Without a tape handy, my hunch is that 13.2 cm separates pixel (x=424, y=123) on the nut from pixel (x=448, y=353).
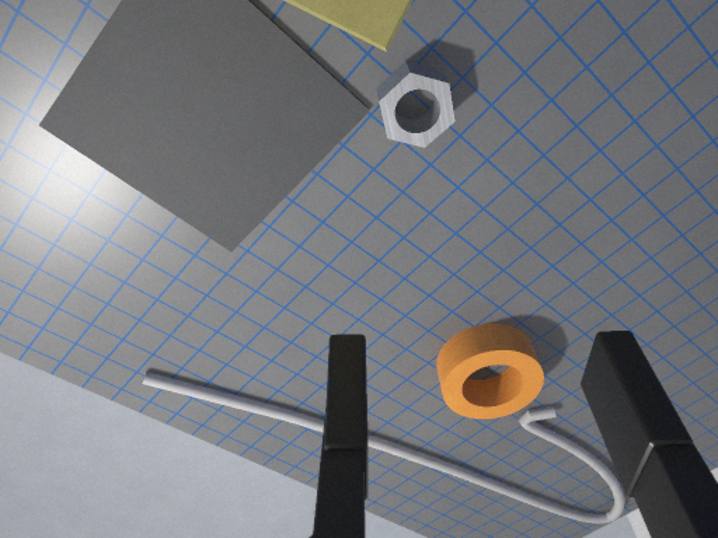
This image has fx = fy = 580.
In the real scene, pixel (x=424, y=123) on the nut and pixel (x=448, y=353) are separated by 12.6 cm, point to point.
